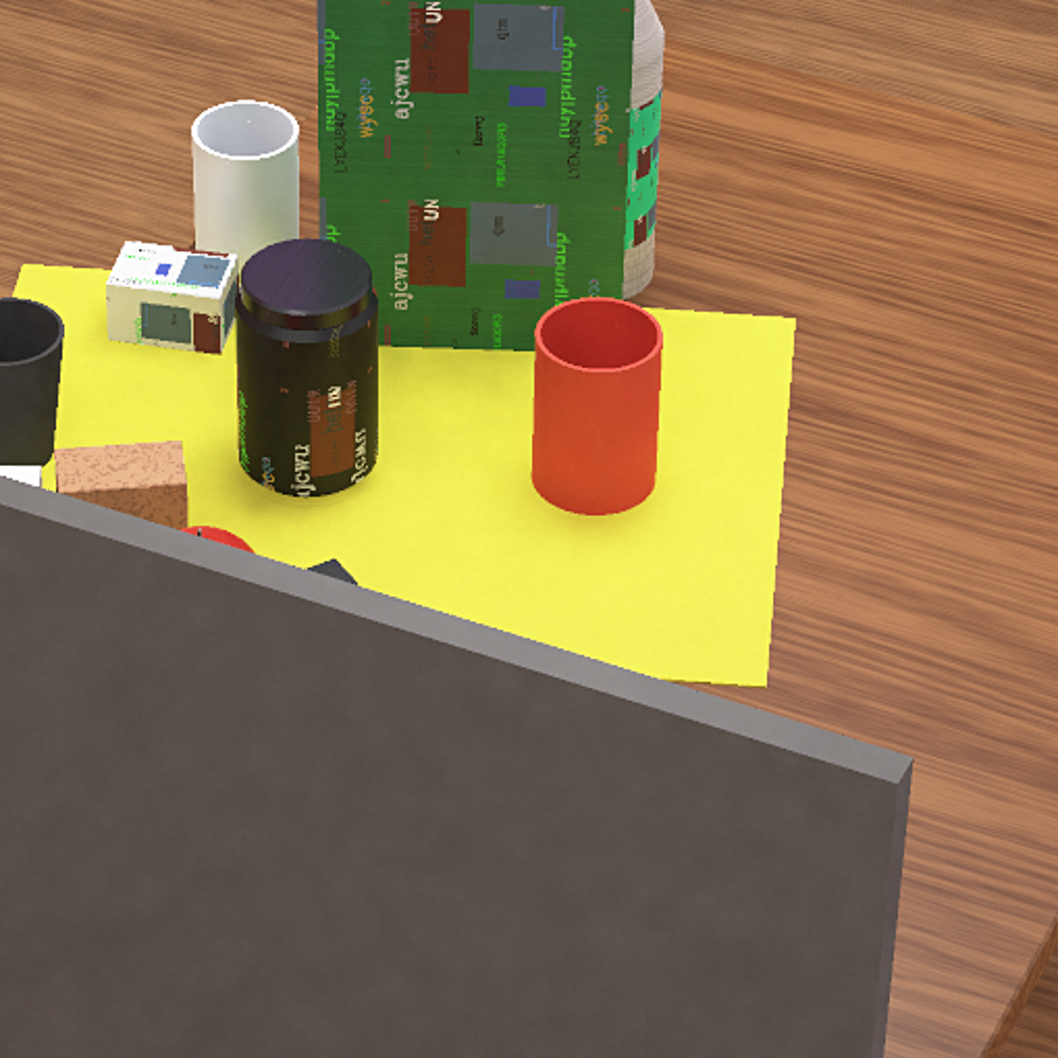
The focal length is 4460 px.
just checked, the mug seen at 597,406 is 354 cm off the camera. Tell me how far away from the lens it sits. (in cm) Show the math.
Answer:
Depth = 354.0 cm, as given
There's nothing to calculate: the depth is 354.0 cm.
